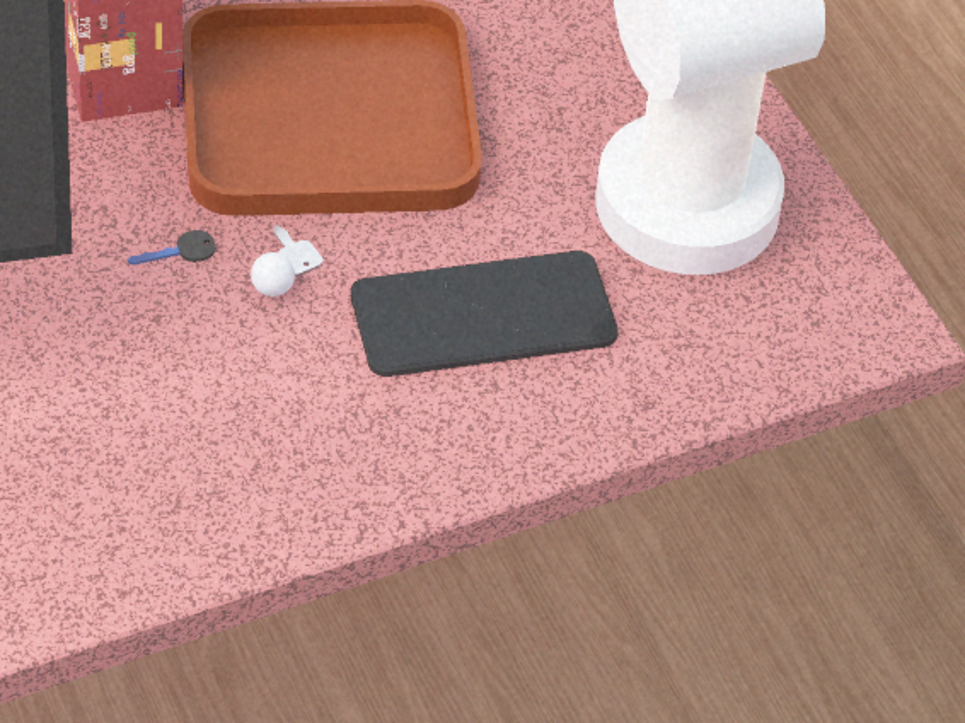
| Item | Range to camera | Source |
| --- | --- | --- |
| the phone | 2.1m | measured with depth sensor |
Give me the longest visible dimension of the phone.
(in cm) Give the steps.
Distance = 210.0 cm (your figure)
Opposite edges: (360, 329), (605, 296)
Size in the image = sqrt((605 - 360)**2 + (329 - 296)**2) = 247 px
Focal length ~ 3350 px
True size = distance * size in the image / focal length = 210.0 * 247 / 3350 = 15.5 cm
